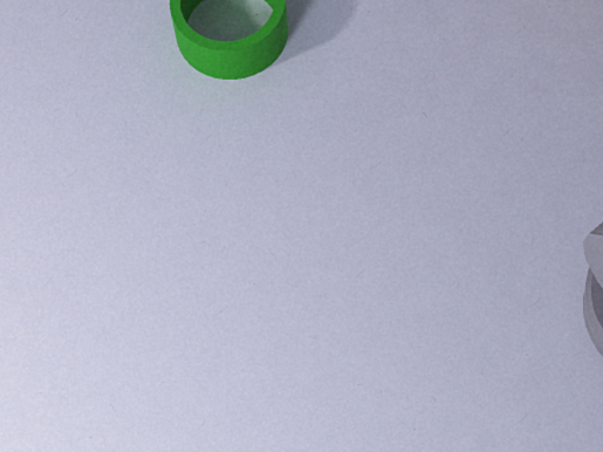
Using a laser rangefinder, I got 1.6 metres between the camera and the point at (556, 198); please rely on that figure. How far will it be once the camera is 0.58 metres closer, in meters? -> 1.02
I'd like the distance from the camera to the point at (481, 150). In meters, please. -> 1.62
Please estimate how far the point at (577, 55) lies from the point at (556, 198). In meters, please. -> 0.13
